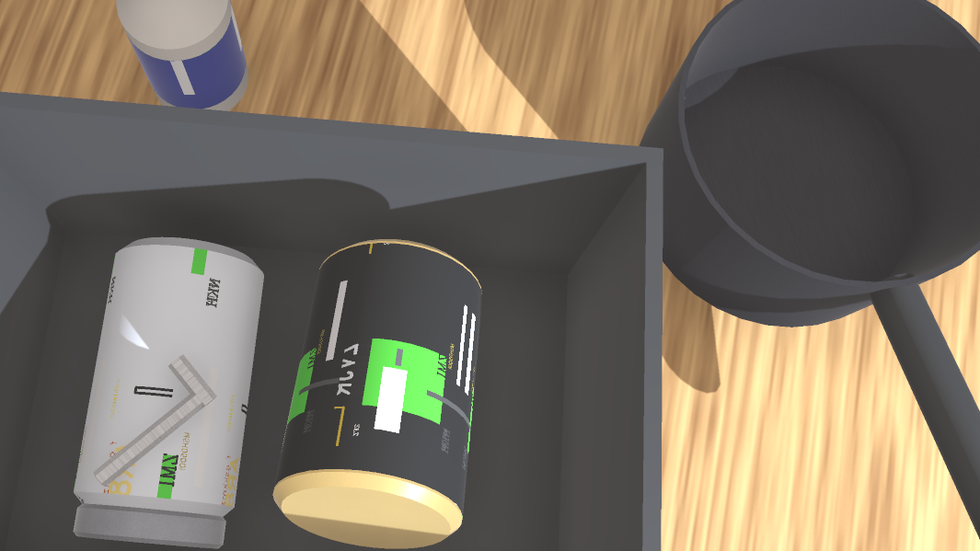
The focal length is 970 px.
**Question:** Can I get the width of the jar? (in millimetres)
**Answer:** 74 millimetres

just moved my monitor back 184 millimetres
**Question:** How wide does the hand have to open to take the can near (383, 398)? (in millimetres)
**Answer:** 70 millimetres

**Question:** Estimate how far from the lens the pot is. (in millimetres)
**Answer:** 570 millimetres

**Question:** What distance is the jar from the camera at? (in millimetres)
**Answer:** 452 millimetres

